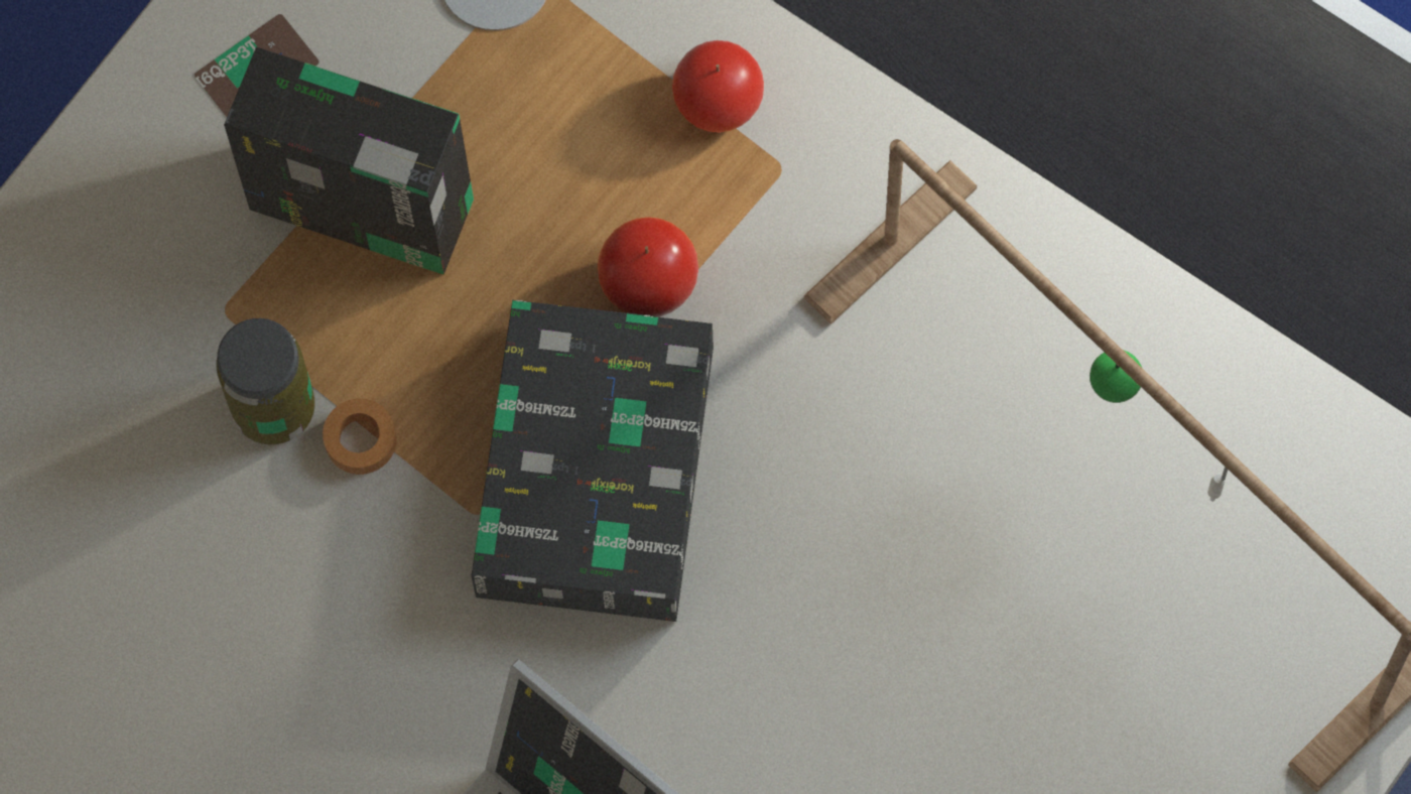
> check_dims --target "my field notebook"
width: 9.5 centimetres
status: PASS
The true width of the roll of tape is 5 centimetres.
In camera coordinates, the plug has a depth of 355 centimetres.
